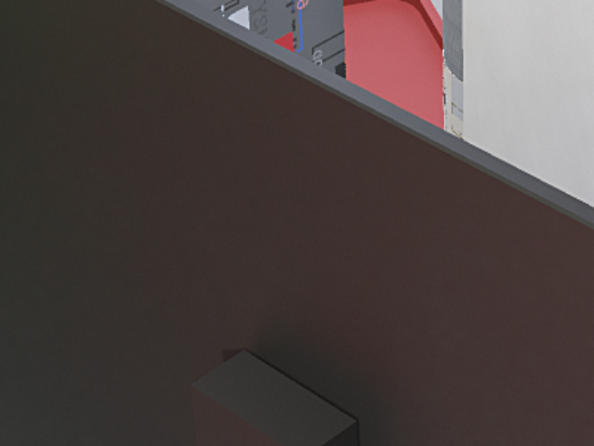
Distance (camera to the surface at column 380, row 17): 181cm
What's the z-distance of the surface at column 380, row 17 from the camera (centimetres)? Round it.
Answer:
181cm
